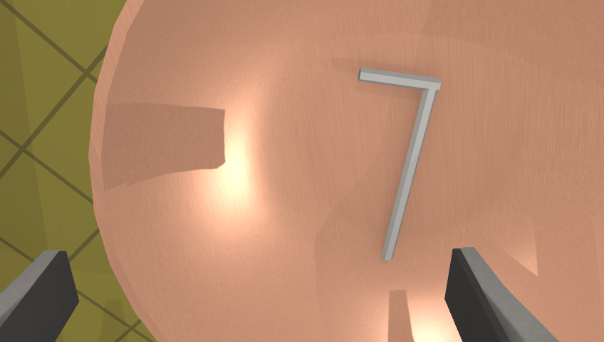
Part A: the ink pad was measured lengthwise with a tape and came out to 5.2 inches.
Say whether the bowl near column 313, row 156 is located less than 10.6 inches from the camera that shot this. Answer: Yes.
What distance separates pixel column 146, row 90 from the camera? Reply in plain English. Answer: Pixel column 146, row 90 is at a depth of 4.8 inches.
